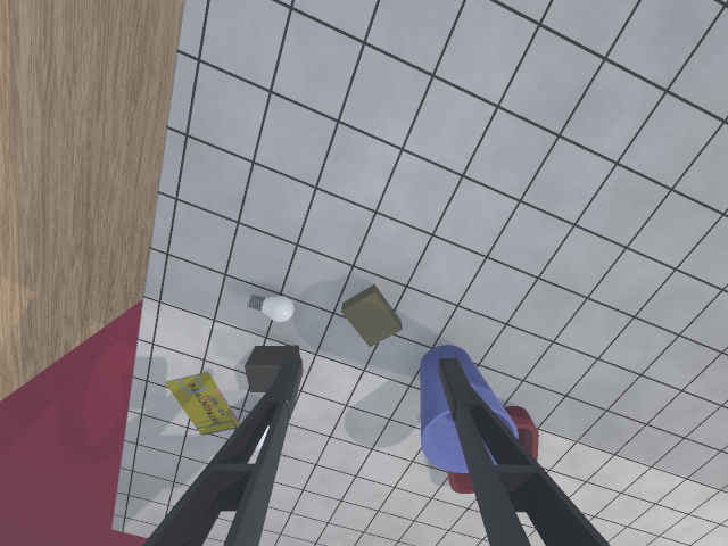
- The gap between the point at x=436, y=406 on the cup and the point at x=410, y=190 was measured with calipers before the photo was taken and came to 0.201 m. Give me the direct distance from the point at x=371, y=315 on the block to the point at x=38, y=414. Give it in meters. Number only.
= 2.61
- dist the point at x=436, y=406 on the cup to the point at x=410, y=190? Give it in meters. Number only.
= 0.201
